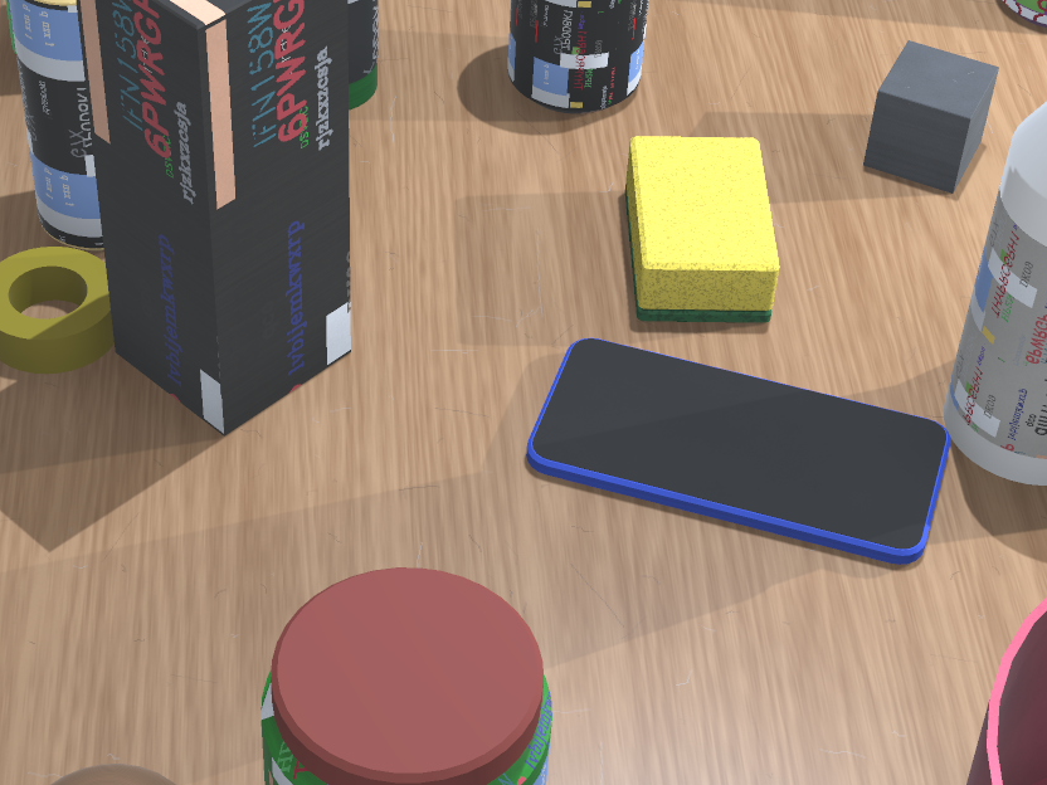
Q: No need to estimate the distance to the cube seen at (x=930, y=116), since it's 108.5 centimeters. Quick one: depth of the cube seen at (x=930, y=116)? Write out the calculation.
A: Distance from the camera: about 108.5 cm, as given
No estimate is needed, so the answer is 108.5 cm.
